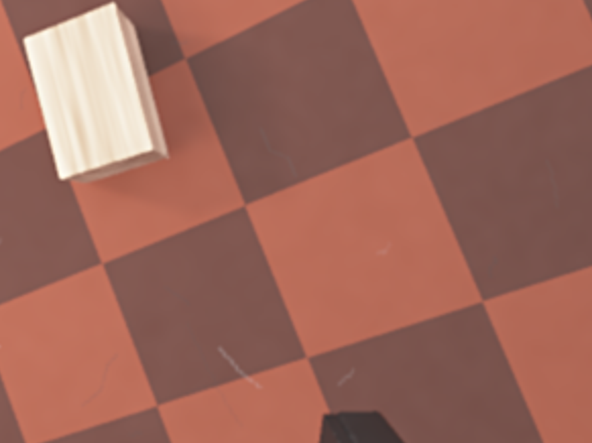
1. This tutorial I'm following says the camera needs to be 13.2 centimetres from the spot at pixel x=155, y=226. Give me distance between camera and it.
22 centimetres.
